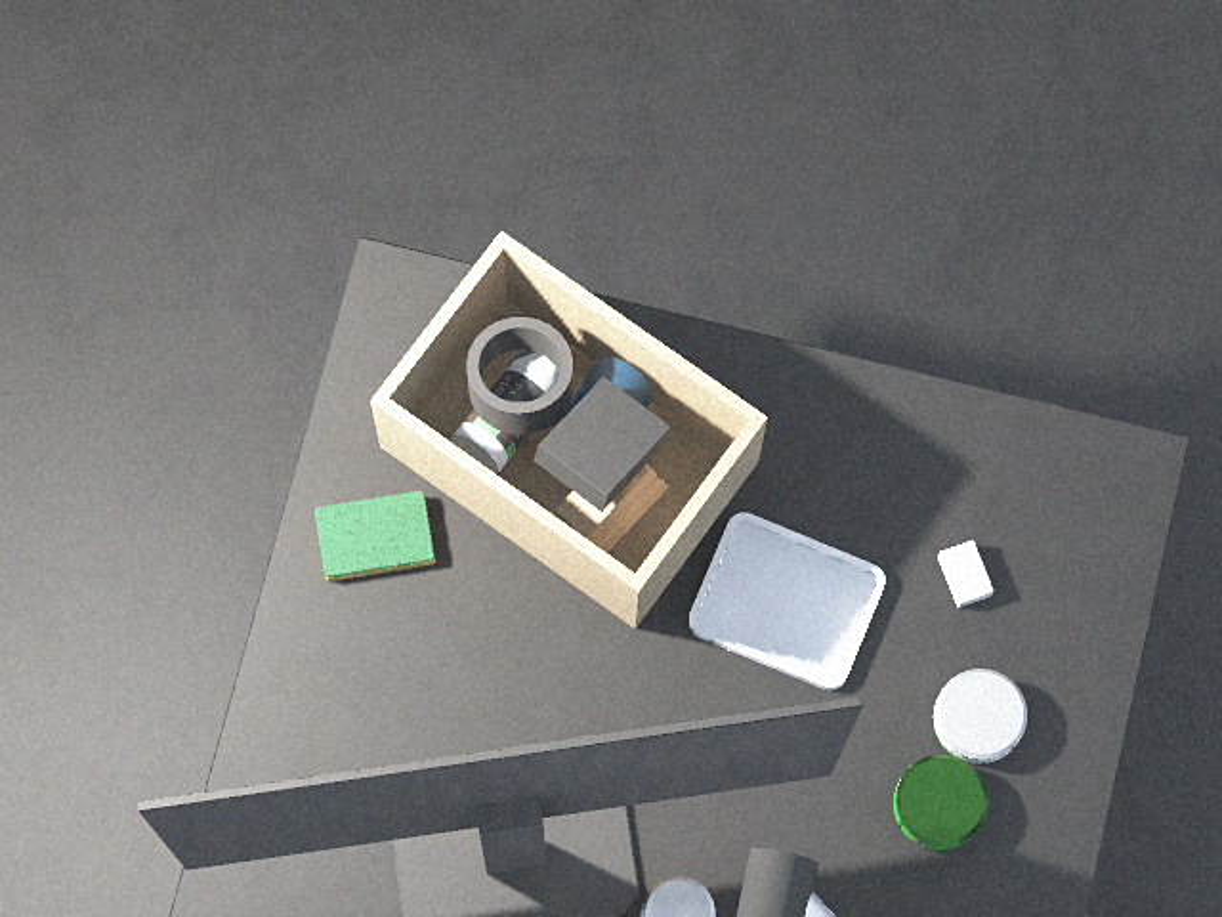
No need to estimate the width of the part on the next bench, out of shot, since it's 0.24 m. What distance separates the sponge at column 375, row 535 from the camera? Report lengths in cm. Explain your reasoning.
Real size ≈ 7.1 cm
Edge pixels: (368, 498), (380, 572)
Apparent size = sqrt((380 - 368)^2 + (572 - 498)^2) = 75 px
Focal length ≈ 3540 px
Distance from the camera = focal length * real size / apparent size = 3540 * 7.1 / 75 = 335.1 cm
